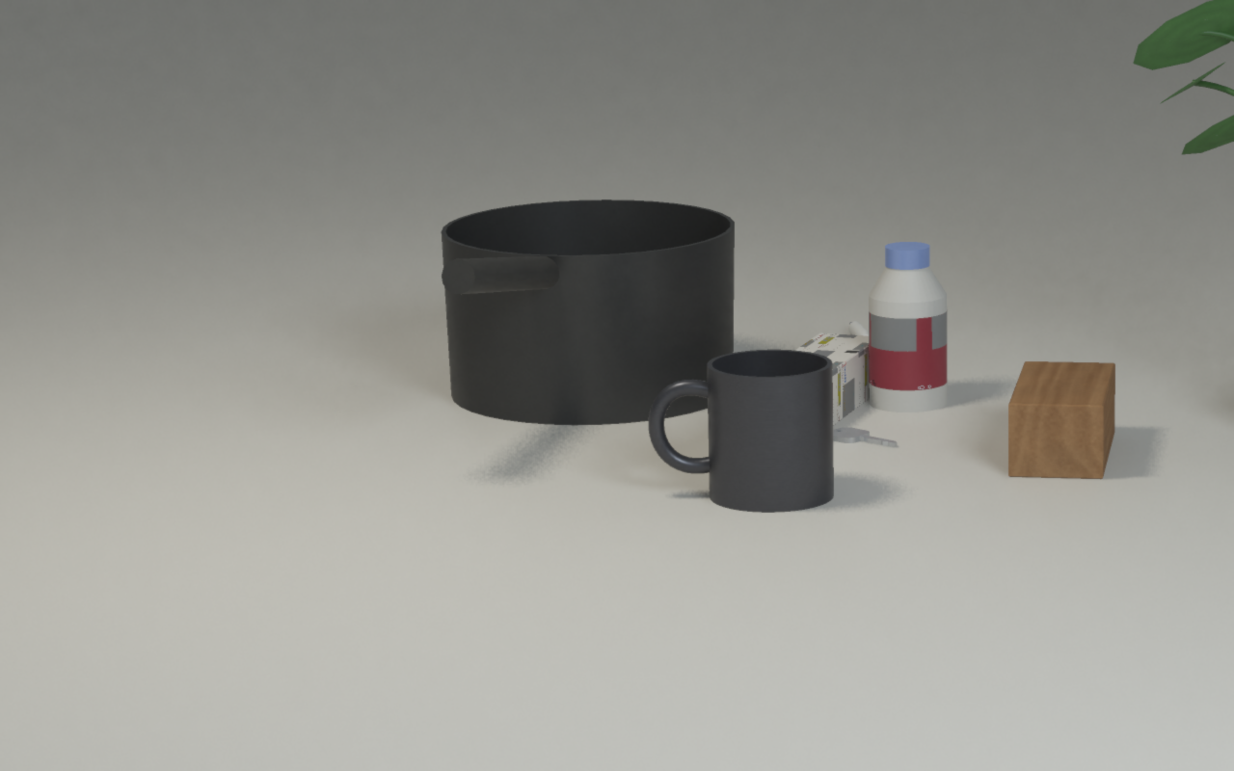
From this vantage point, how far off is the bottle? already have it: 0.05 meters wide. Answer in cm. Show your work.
Physical size = 5.0 cm (from the question)
Edges: (869, 327), (946, 327)
Size in the image = 946 − 869 = 77 px
Focal length ≈ 3840 px
Distance from the camera = focal length × physical size / size in the image = 3840 × 5.0 / 77 = 249.4 cm
